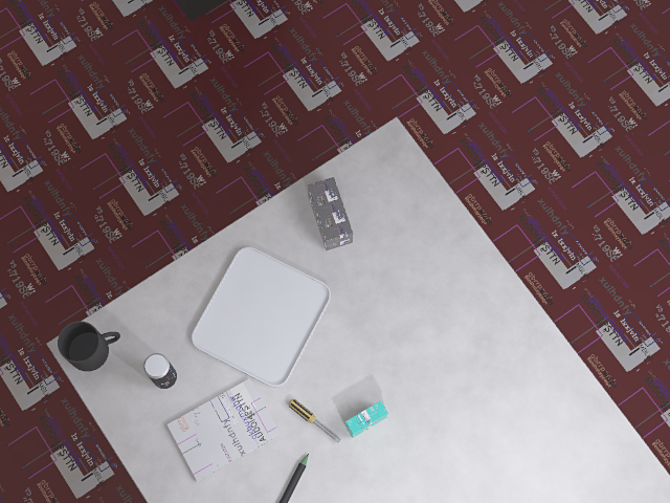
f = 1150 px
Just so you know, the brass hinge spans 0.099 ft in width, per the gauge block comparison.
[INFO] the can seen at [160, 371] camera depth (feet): 8
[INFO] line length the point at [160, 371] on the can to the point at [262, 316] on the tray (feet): 1
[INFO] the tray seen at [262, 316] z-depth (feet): 8
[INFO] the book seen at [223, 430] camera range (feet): 8
